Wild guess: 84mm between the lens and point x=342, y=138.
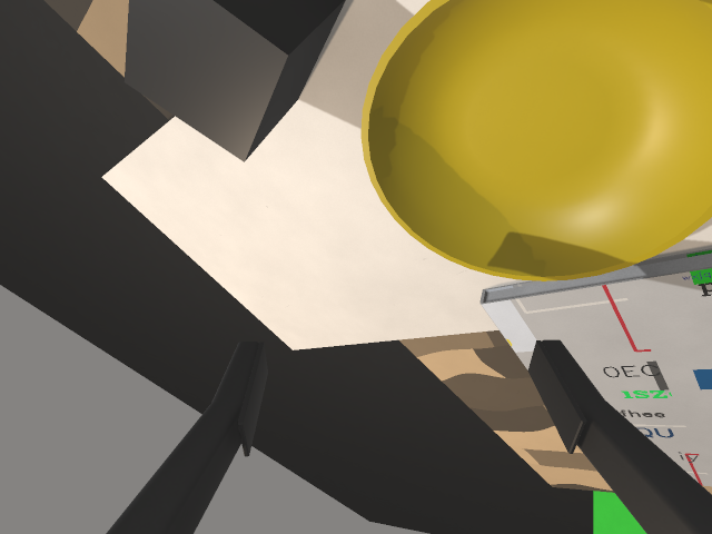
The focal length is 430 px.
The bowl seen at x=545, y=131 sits 171mm from the camera.
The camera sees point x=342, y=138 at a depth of 212mm.
